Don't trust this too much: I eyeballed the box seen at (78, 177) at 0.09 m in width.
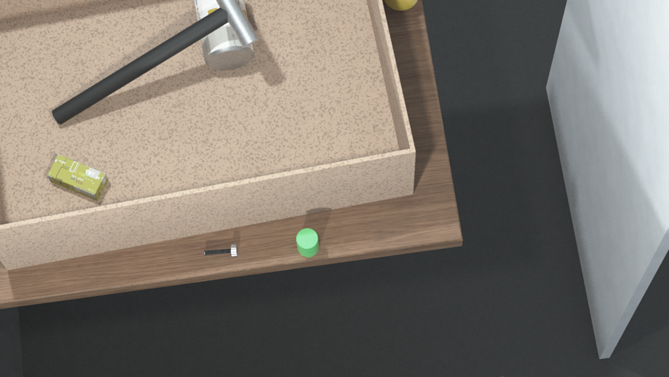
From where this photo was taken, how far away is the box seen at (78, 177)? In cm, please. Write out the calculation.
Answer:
Physical span ≈ 4.1 cm
Edges: (72, 190), (83, 164)
Apparent span = √((83 − 72)² + (190 − 164)²) = 28 px
Focal length ≈ 1620 px
Distance from the camera = focal length × physical span / apparent span = 1620 × 4.1 / 28 = 237.2 cm
